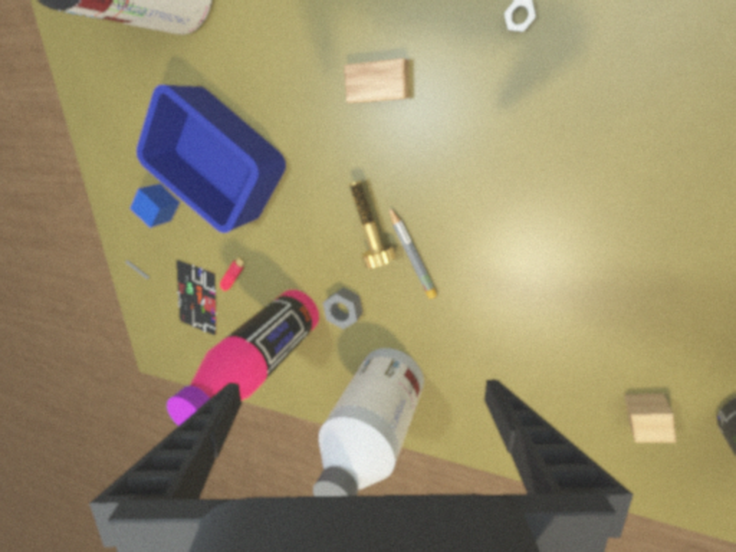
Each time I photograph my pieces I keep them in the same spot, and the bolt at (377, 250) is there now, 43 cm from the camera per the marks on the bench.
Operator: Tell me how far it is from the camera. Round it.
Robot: 43 cm
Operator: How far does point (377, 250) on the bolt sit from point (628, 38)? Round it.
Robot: 28 cm
